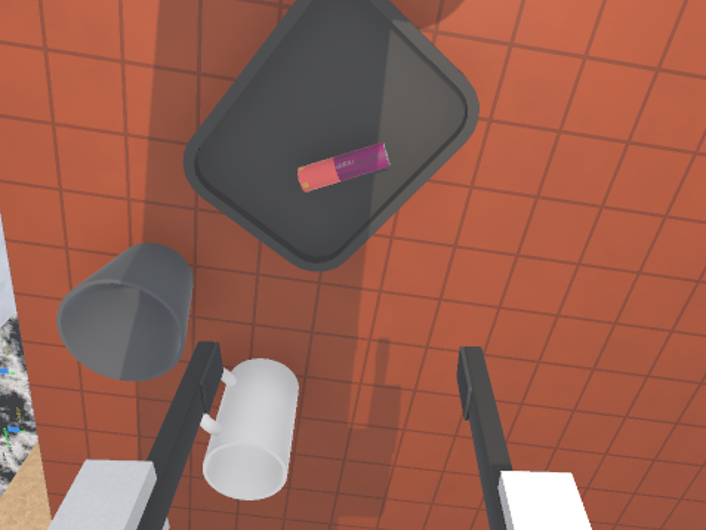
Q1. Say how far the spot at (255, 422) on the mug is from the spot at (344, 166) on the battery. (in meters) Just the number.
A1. 0.211

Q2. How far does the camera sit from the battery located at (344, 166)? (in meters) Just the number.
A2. 0.403

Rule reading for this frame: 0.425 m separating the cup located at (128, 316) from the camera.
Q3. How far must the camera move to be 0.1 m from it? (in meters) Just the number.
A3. 0.325

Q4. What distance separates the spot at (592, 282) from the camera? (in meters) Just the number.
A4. 0.43

